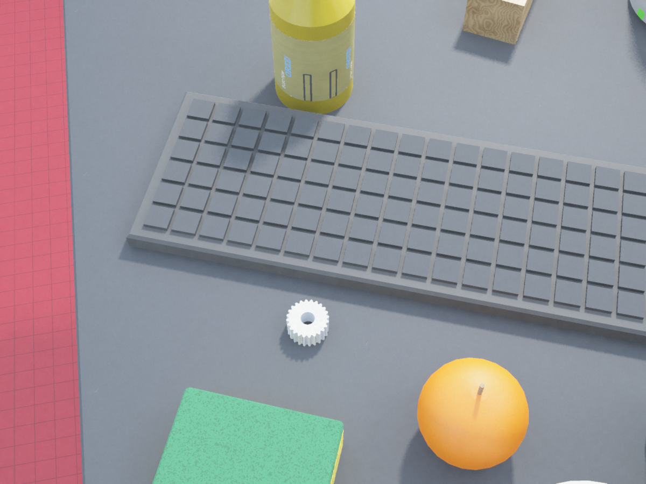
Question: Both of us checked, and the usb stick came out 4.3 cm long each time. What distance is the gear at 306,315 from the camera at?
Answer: 55.4 cm.

